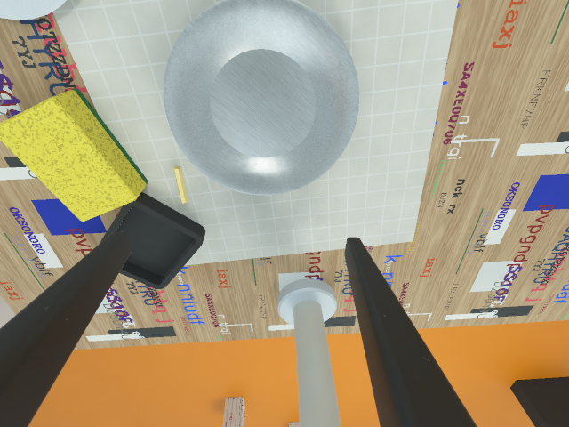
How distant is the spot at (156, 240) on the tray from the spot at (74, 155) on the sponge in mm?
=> 143 millimeters
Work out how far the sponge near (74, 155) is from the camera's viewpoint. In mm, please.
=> 277 millimeters
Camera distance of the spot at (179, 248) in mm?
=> 393 millimeters
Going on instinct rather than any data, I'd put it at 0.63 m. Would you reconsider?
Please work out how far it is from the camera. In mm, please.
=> 393 millimeters
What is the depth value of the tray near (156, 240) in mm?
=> 384 millimeters
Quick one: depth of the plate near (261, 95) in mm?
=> 289 millimeters
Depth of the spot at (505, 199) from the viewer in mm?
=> 378 millimeters
